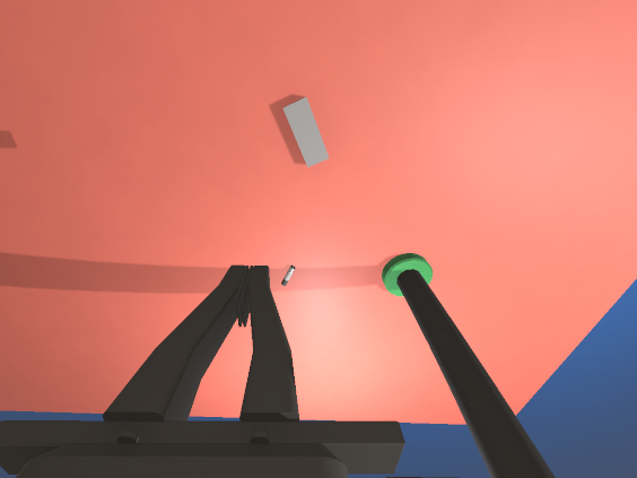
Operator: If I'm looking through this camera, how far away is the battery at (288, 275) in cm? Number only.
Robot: 48.1
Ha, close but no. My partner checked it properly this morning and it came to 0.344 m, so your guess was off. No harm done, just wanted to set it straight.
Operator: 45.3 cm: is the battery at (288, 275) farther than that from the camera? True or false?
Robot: False
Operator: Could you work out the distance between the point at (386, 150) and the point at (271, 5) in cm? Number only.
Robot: 16.9
